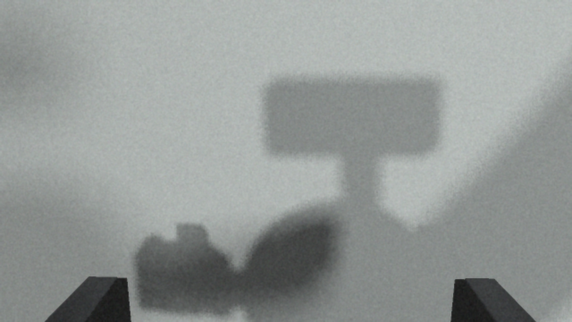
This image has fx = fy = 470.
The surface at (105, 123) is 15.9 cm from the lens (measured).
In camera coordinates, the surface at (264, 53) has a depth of 15.3 cm.
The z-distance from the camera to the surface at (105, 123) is 15.9 cm.
